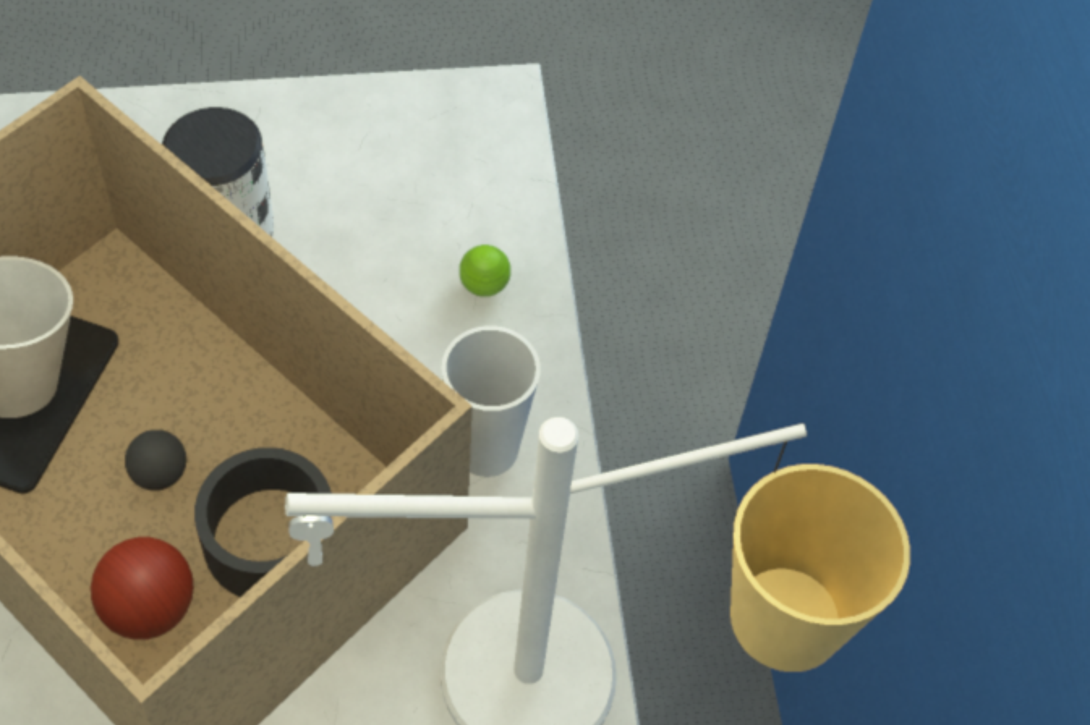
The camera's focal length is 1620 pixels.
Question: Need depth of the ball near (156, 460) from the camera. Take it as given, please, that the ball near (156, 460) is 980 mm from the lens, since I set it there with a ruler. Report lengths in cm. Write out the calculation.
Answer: Depth ≈ 98.0 cm (given)
Answer: 98.0 cm
